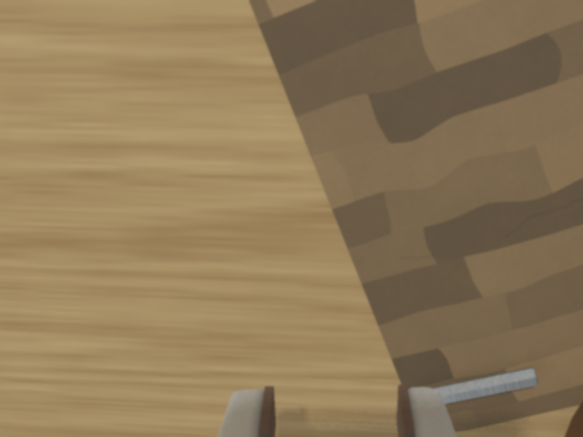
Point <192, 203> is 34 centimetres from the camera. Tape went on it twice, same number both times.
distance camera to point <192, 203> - 34 centimetres
